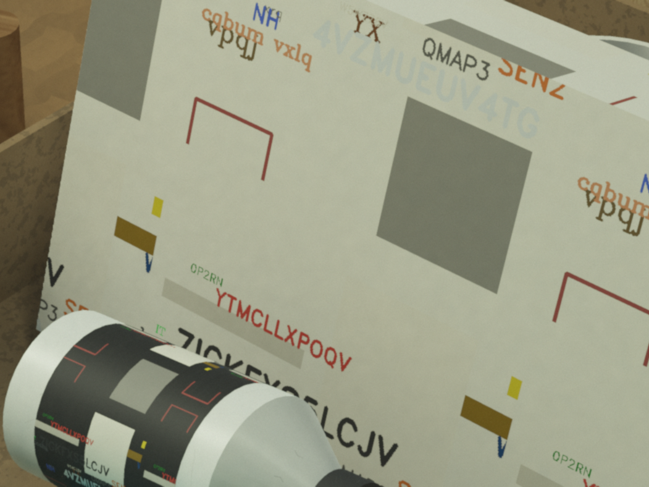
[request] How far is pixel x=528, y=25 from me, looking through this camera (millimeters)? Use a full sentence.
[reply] Seen from the camera, pixel x=528, y=25 lies at a depth of 863 mm.
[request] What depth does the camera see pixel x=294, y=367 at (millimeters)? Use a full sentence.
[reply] Along the camera's viewing axis, pixel x=294, y=367 is 906 mm out.
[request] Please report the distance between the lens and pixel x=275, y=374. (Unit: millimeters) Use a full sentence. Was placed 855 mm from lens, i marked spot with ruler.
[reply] The distance between the lens and pixel x=275, y=374 is 855 mm.
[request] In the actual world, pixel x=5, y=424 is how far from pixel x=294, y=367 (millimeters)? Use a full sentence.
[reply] A straight line from pixel x=5, y=424 to pixel x=294, y=367 would be 107 mm long.
